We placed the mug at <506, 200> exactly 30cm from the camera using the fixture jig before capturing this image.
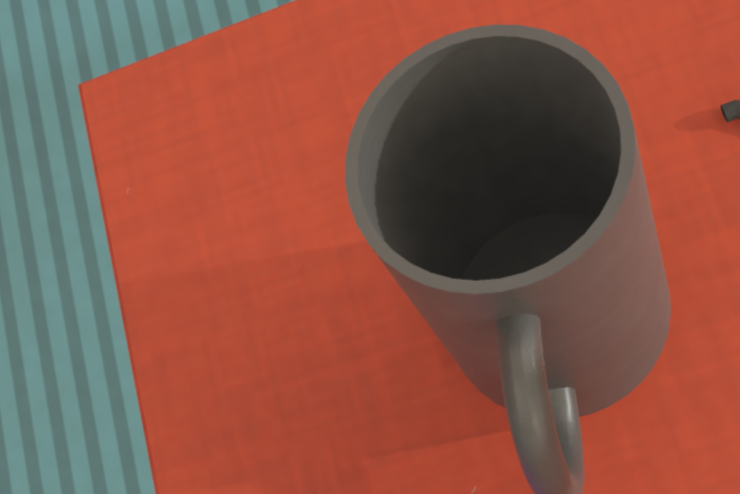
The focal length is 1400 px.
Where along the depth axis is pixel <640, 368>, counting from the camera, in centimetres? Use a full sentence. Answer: In camera coordinates, pixel <640, 368> has a depth of 28.7cm.
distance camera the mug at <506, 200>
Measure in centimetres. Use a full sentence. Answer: The range from the camera to the mug at <506, 200> is 30cm.
